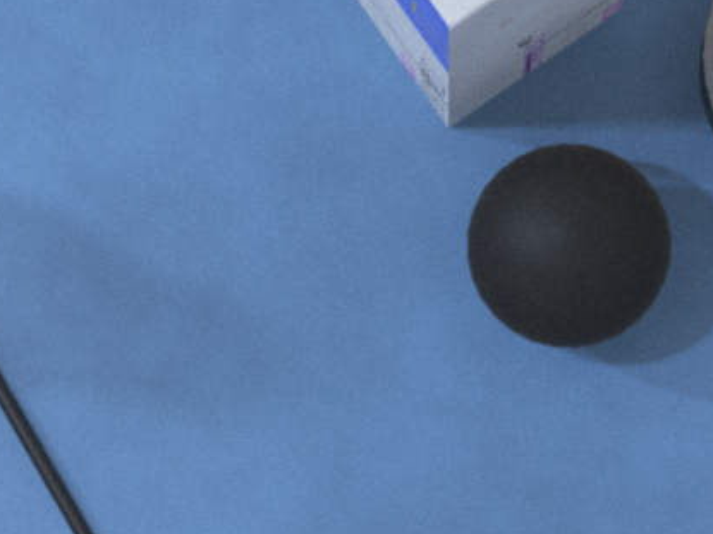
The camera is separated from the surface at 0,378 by 144 cm.
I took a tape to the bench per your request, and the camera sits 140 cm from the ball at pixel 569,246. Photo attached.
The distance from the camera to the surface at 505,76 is 144 cm.
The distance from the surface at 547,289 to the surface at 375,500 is 9 cm.
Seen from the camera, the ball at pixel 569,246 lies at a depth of 140 cm.
